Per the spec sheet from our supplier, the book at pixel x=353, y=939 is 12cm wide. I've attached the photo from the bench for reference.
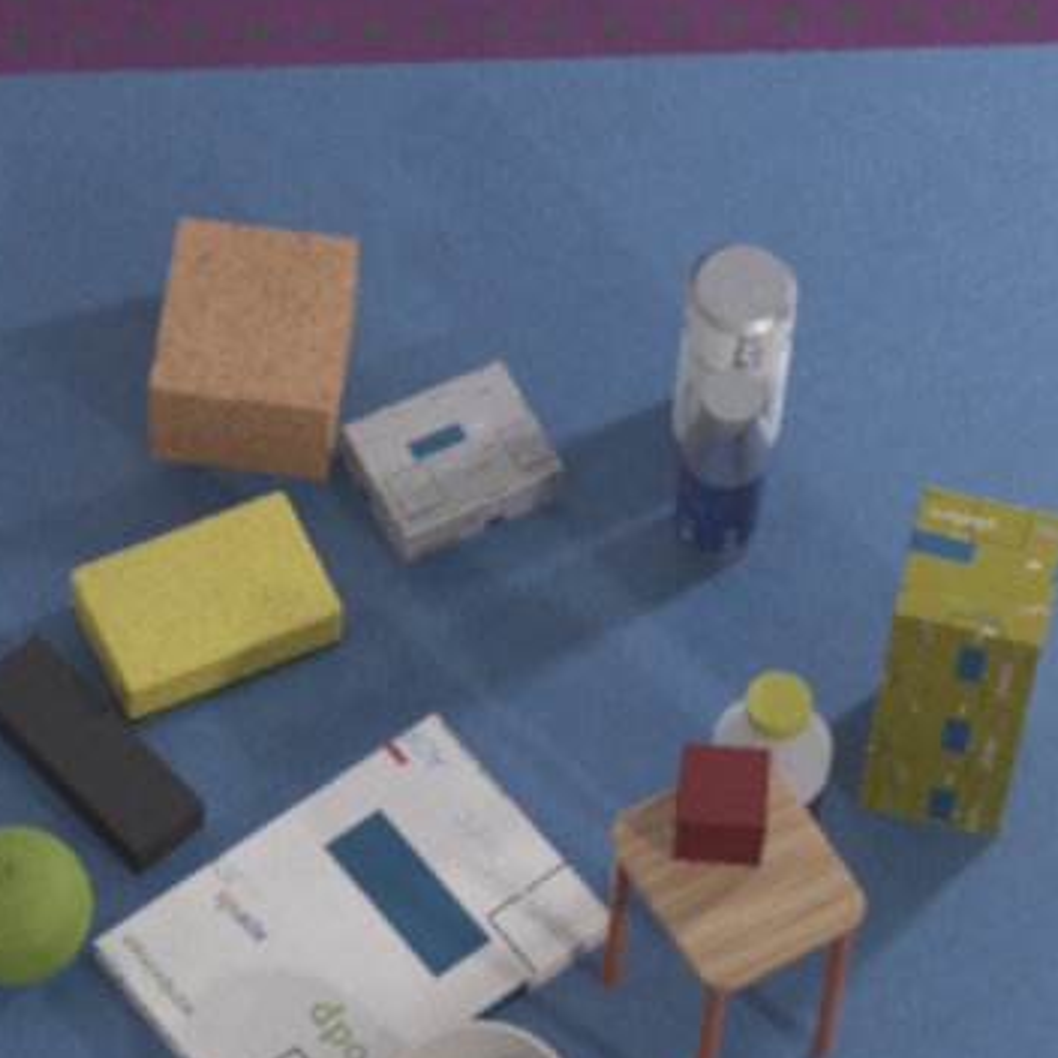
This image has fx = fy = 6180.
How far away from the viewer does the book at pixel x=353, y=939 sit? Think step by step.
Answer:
Real size ≈ 12.0 cm (as stated)
Edge pixels: (273, 821), (420, 1034)
Size in pixels = √((420 − 273)² + (1034 − 821)²) = 259 px
Distance from the camera = focal length × real size ÷ size in pixels = 6180 × 12.0 ÷ 259 = 286.3 cm
